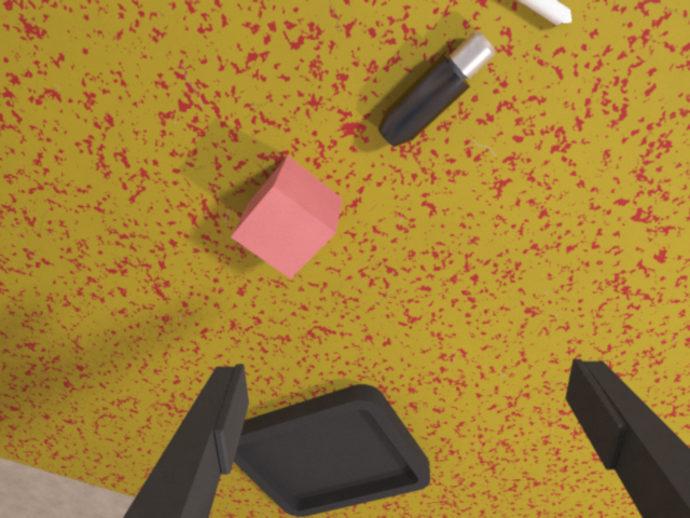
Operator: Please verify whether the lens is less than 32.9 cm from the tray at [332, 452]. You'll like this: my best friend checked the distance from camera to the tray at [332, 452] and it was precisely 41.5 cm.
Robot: no
